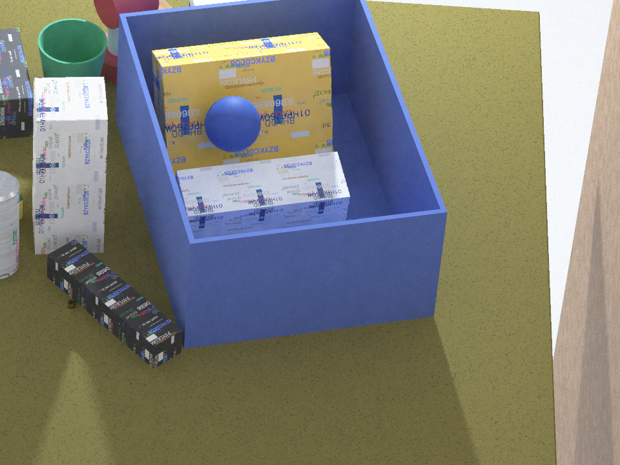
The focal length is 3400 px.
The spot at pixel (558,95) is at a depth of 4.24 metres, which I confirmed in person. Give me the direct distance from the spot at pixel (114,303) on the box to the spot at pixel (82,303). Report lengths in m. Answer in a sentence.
The vector from the spot at pixel (114,303) on the box to the spot at pixel (82,303) has a length of 0.04 metres.

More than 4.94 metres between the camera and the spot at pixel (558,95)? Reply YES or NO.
NO.

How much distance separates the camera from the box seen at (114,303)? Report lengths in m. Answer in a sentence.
The camera sees the box seen at (114,303) at a depth of 3.1 metres.

